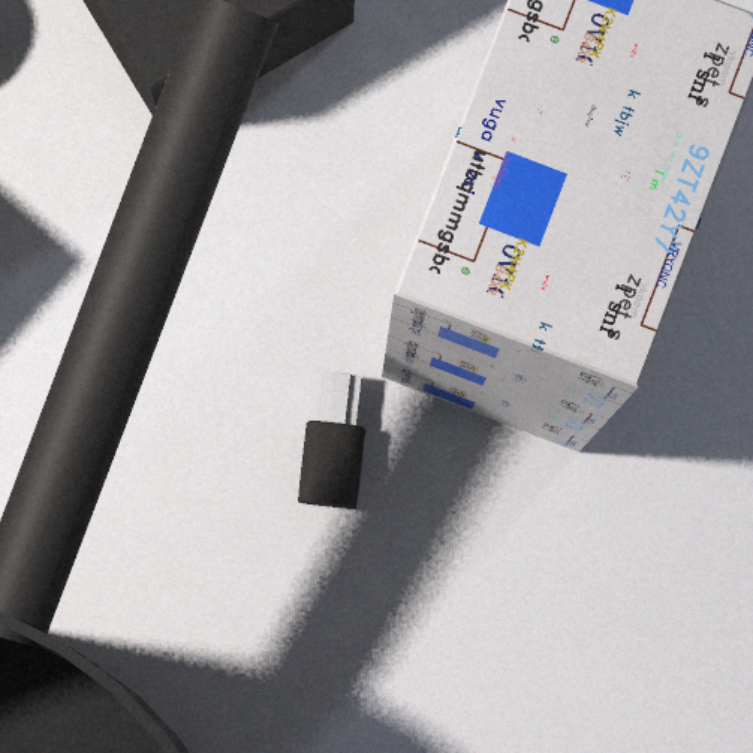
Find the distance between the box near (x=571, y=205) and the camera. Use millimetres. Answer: The range from the camera to the box near (x=571, y=205) is 703mm.
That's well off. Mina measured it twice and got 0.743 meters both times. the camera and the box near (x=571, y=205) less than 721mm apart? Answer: No.
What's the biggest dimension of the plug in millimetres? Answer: The true length of the plug, not its pixel size, is 41mm.
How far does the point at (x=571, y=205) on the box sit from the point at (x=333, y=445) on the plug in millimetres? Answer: A straight line from the point at (x=333, y=445) on the plug to the point at (x=571, y=205) on the box would be 183mm long.
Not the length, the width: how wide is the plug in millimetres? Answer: In reality, the plug is 18mm wide.
